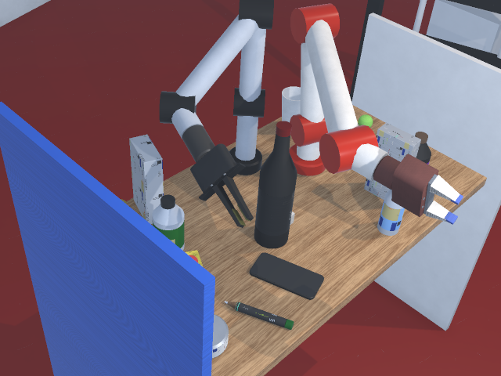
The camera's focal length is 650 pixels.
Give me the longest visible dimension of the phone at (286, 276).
0.14 m.
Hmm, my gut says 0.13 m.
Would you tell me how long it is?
0.14 m.
